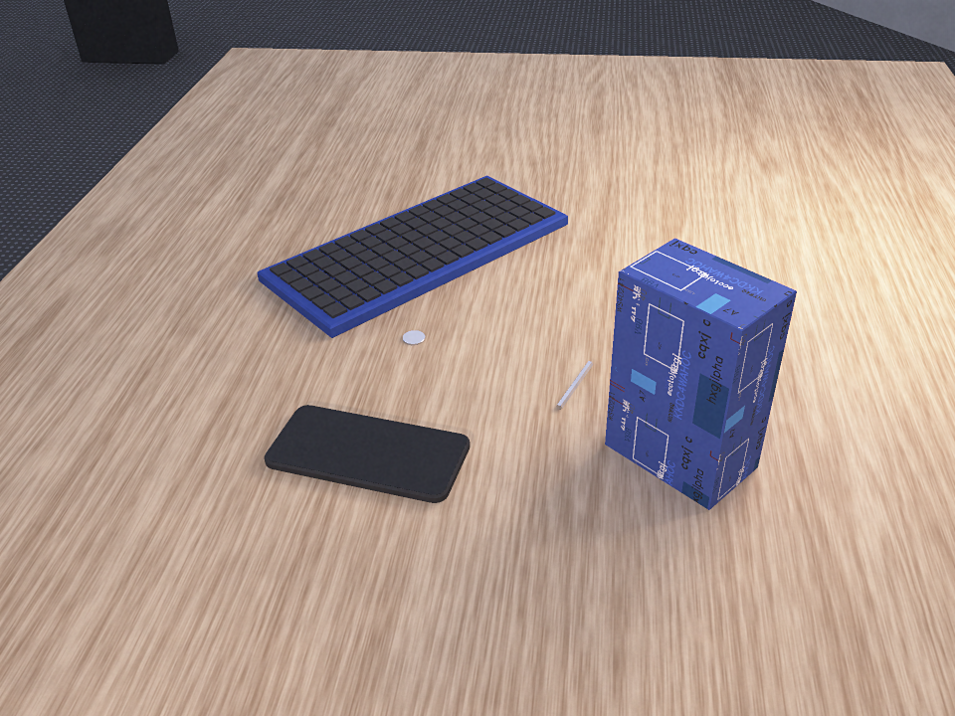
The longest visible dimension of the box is 17 cm.
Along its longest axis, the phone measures 14.8 cm.
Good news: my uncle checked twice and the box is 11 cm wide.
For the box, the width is 11 cm.
